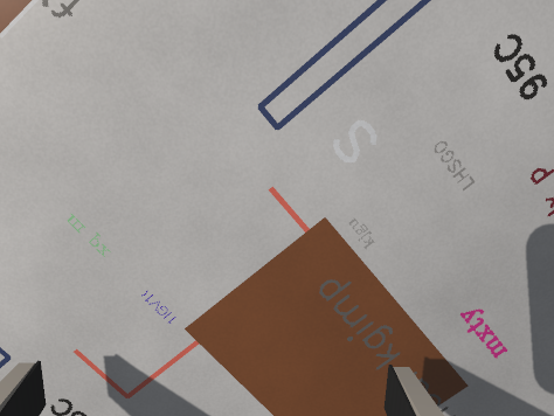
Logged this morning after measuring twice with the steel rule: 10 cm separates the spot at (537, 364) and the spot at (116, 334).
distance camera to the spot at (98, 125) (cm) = 10.4
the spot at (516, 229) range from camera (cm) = 11.7
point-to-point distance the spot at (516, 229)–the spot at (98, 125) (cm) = 9.1
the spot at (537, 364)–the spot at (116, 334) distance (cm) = 10
